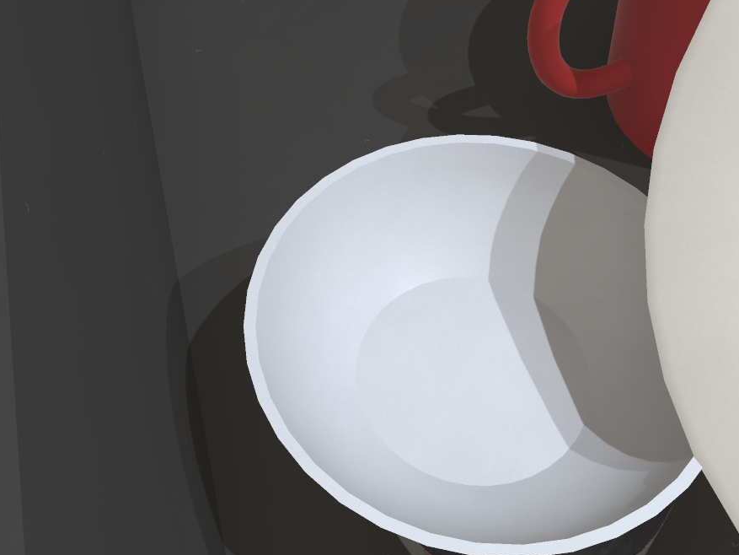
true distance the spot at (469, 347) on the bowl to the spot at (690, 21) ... 118mm
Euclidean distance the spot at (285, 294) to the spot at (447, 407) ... 53mm
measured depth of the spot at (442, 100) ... 380mm
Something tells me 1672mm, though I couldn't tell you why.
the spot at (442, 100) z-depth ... 380mm
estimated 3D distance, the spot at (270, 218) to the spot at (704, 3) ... 162mm
